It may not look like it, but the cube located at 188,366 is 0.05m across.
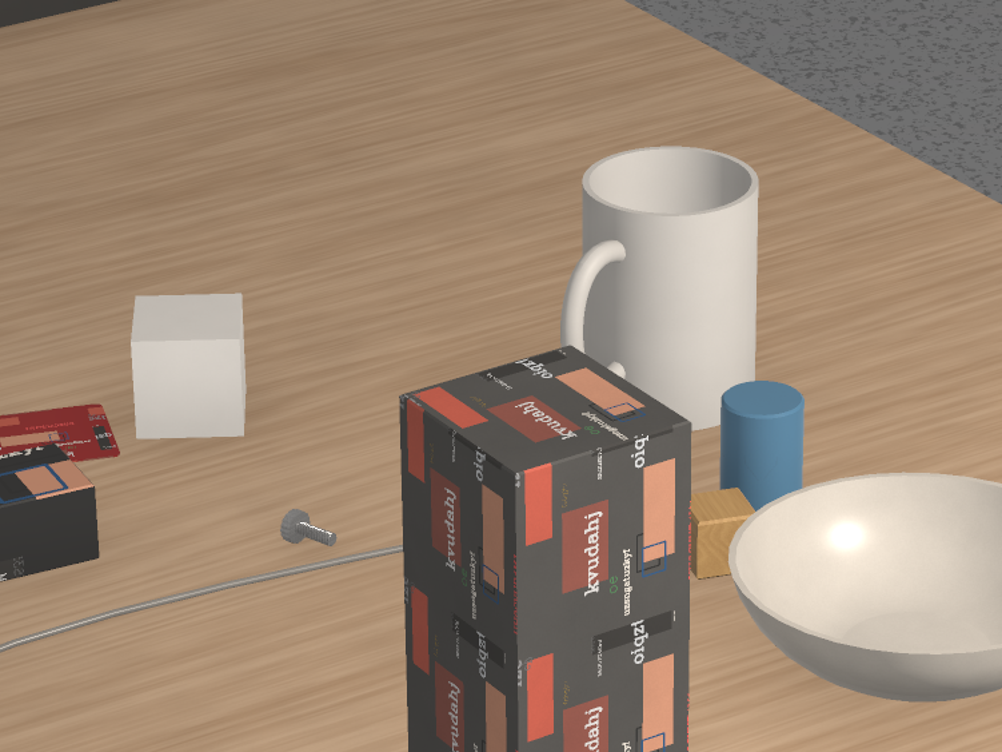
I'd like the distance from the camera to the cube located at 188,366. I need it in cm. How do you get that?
Actual size ≈ 5.0 cm (from the question)
Edge pixels: (133, 367), (245, 364)
Size in the image = √((245 − 133)² + (367 − 364)²) = 112 px
Focal length ≈ 4280 px
Depth = focal length × actual size / size in the image = 4280 × 5.0 / 112 = 191.1 cm
